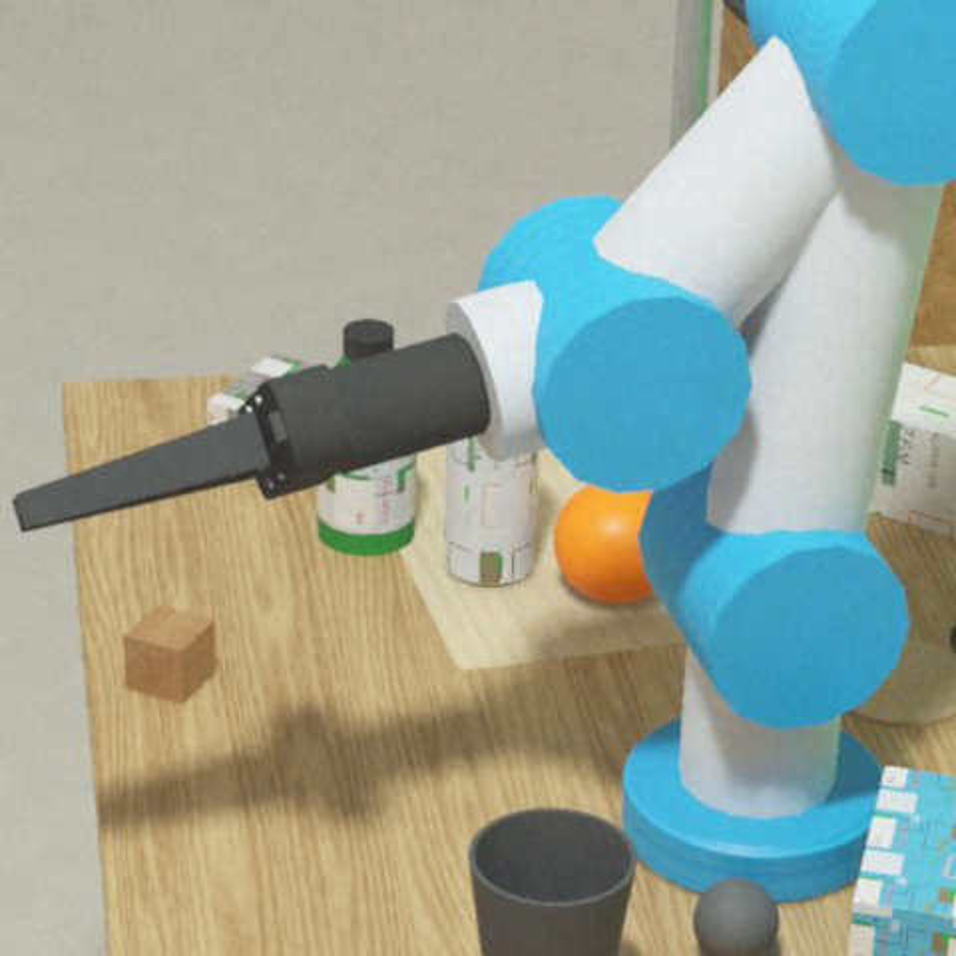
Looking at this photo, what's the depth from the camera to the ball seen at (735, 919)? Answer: 5.8 ft.
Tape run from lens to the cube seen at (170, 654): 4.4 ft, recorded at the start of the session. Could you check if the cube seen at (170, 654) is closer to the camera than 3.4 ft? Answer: No.
